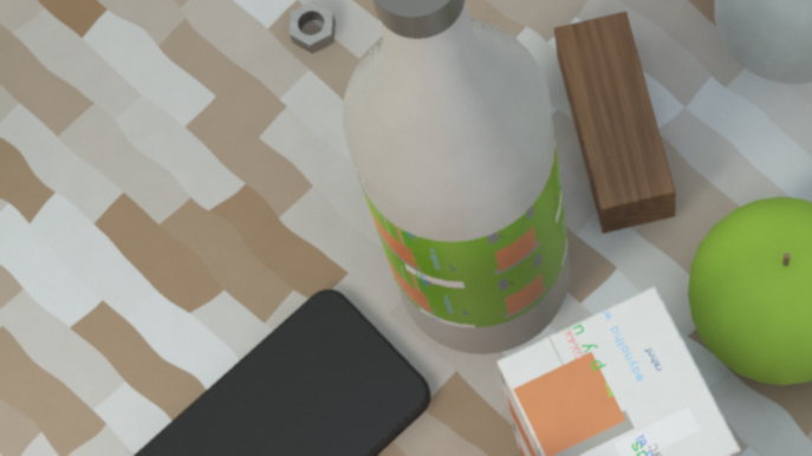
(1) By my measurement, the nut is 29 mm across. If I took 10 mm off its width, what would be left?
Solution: 19 mm
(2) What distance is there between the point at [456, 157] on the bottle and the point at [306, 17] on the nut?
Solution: 353 mm
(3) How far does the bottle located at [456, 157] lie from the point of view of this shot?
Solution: 1056 mm
